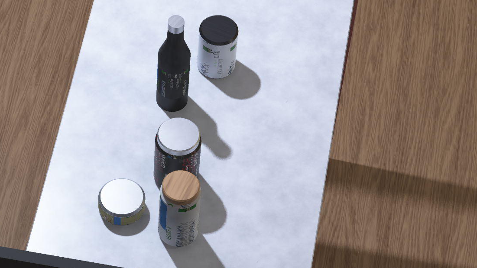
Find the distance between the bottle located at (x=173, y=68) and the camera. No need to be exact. 320 cm
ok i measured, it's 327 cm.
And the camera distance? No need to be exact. 327 cm
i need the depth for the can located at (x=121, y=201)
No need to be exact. 322 cm
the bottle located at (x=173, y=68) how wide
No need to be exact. 6 cm
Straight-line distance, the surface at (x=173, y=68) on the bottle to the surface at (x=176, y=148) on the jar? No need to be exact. 19 cm
